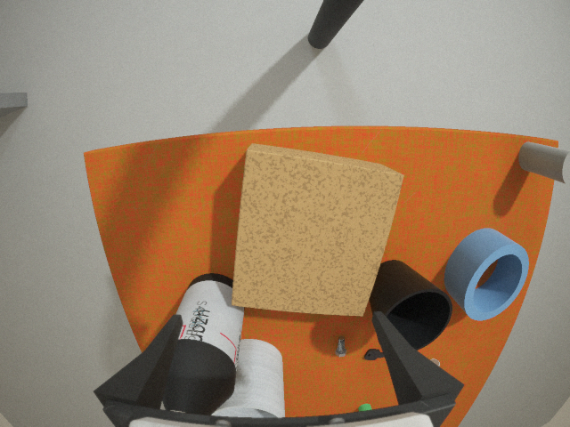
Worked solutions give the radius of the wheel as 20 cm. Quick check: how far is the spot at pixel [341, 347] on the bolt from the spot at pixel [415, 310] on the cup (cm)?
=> They're about 10.1 cm apart.
